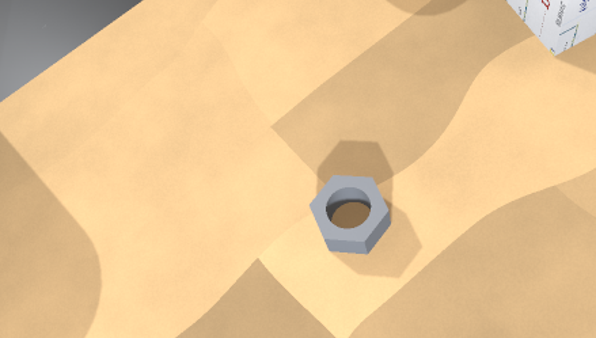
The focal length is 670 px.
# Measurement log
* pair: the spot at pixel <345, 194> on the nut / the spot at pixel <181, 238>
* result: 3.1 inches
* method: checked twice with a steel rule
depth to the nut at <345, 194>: 11.5 inches.
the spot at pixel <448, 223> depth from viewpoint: 11.2 inches.
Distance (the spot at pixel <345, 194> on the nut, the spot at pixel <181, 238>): 3.1 inches.
